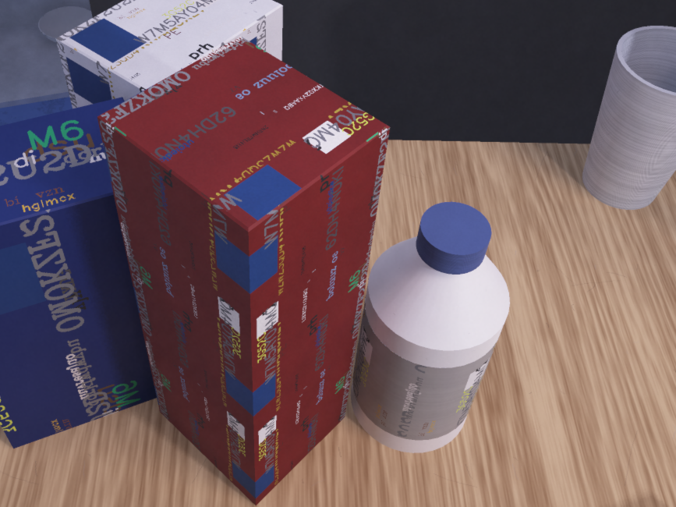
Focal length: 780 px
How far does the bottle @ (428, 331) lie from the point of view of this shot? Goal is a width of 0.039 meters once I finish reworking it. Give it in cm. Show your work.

Actual size: about 6.2 cm
Endpoints: (363, 315), (497, 338)
Size in the image = sqrt((497 - 363)^2 + (338 - 315)^2) = 136 px
Distance = focal length * actual size / size in the image = 780 * 6.2 / 136 = 35.6 cm
